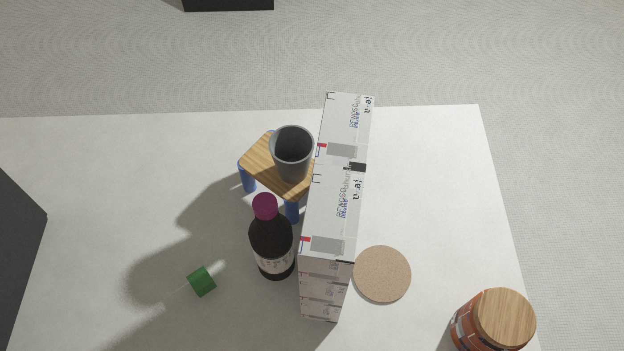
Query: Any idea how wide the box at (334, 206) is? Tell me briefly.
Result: 55 mm
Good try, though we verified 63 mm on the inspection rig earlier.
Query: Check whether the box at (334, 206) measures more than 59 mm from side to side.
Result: Yes
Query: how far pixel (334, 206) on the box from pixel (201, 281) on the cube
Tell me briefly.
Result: 373 mm
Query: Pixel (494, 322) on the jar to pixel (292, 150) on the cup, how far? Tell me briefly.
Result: Straight line: 421 mm.
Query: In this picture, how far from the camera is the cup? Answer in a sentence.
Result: It's 825 mm away.
